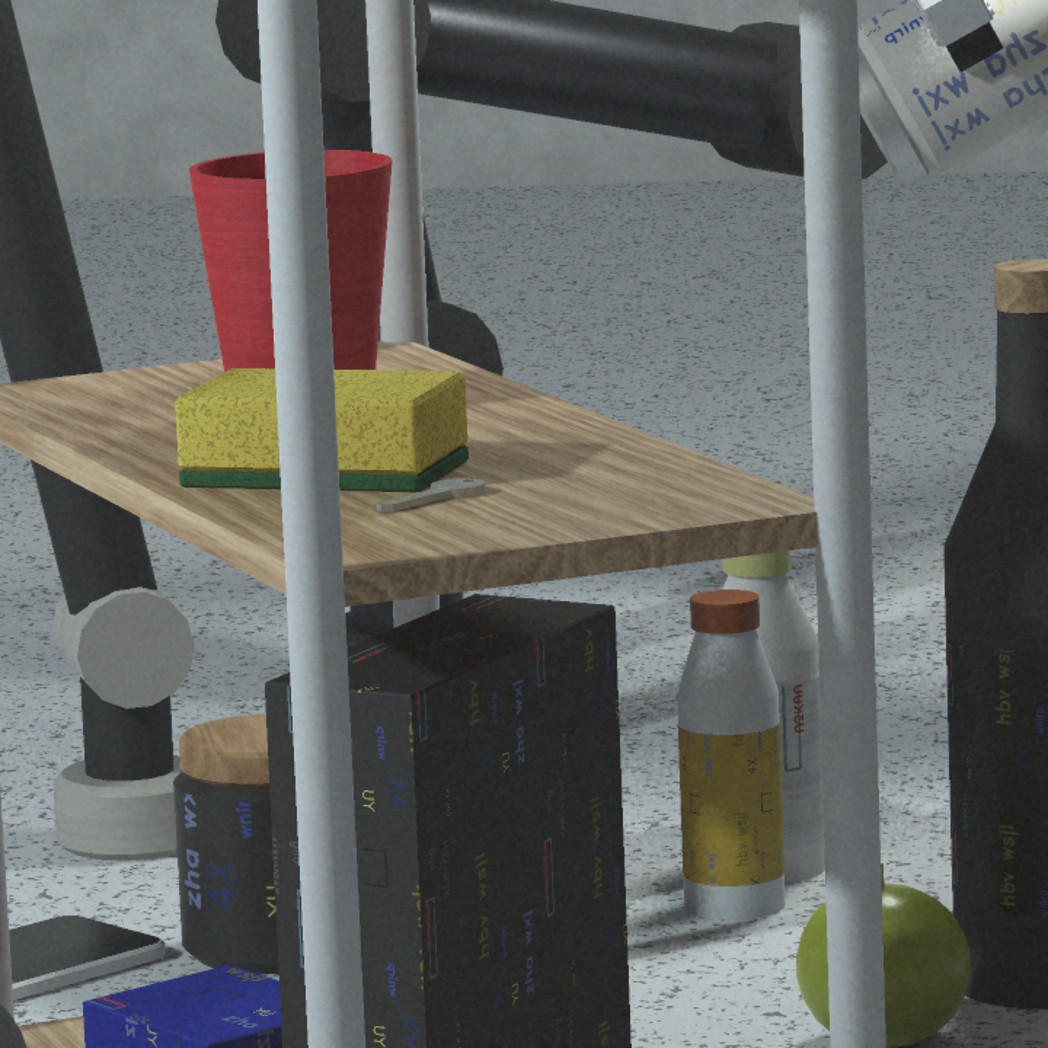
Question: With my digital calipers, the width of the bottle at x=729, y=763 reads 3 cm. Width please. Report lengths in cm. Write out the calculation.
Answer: Real span ≈ 3.0 cm (from the question)
Answer: 3.0 cm
